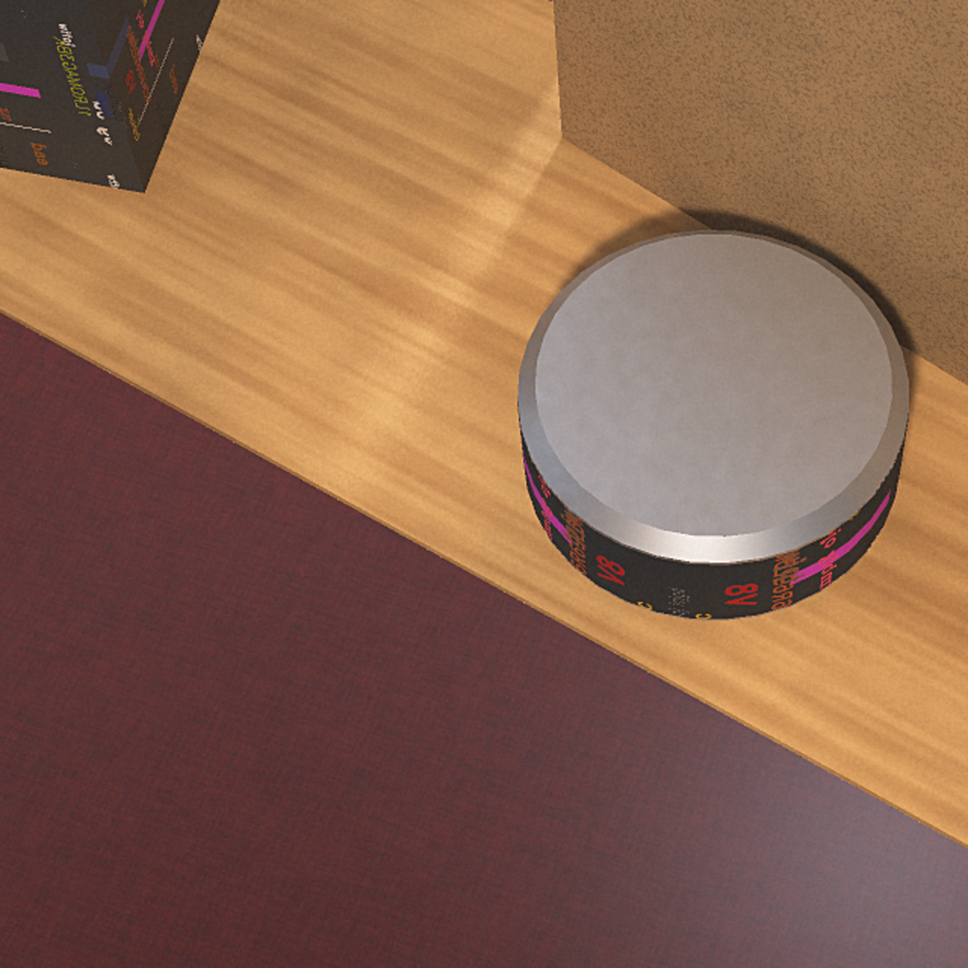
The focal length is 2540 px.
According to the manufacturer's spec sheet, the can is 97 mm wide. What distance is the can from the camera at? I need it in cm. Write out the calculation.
Real size ~ 9.7 cm (given)
Edges: (521, 425), (906, 425)
Size in pixels = 906 - 521 = 385 px
Depth = focal length * real size / size in pixels = 2540 * 9.7 / 385 = 64.0 cm
